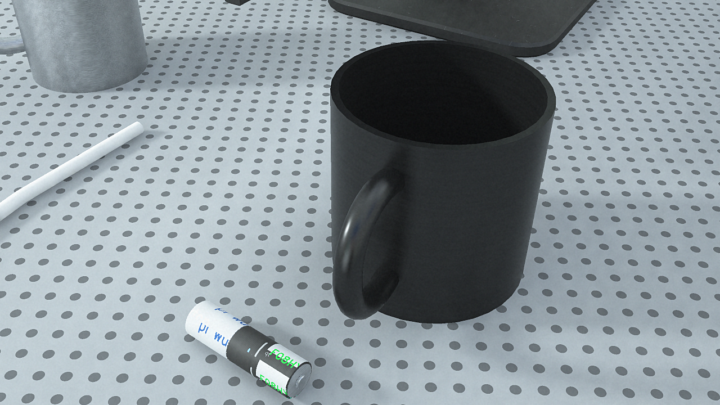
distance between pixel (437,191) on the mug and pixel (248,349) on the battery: 8.6cm.
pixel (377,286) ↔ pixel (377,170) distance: 4.5cm.
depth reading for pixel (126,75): 44.4cm.
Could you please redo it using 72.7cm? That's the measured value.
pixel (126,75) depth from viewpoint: 72.7cm.
